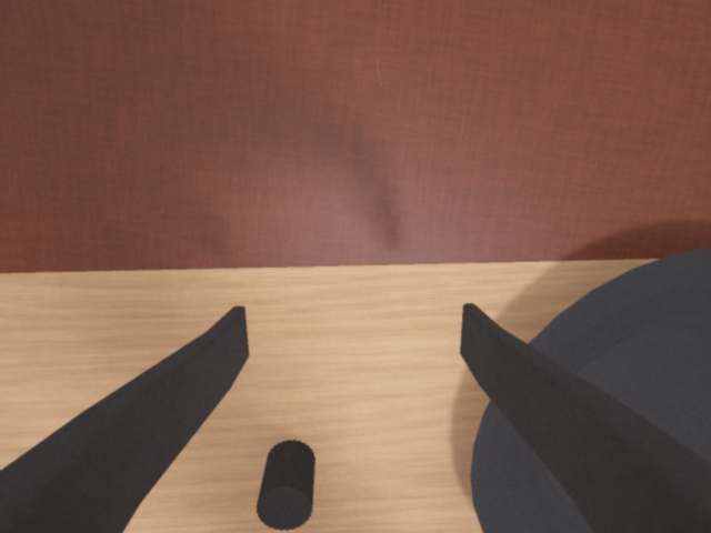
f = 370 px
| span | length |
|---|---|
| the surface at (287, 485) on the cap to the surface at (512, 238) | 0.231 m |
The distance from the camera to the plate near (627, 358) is 0.286 m.
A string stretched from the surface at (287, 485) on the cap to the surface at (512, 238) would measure 0.231 m.
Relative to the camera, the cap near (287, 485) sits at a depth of 0.252 m.
